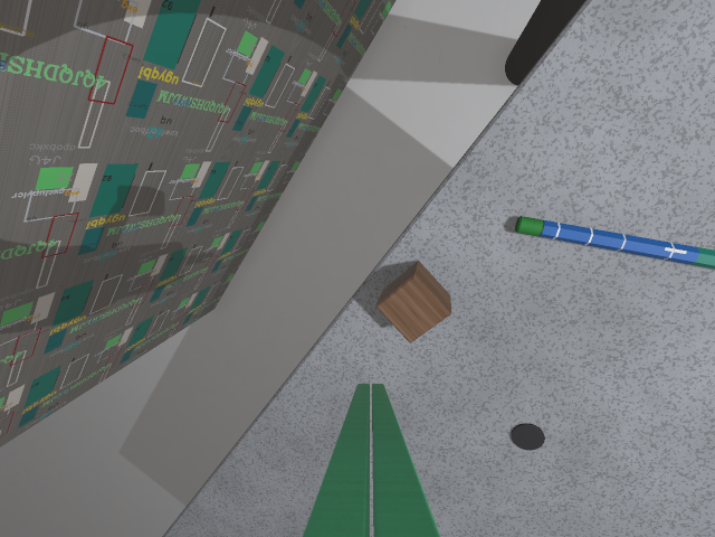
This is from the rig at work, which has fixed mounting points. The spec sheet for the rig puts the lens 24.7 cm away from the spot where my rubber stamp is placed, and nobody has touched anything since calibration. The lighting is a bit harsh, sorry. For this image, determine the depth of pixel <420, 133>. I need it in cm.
90.7
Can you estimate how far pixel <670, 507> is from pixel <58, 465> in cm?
246.3
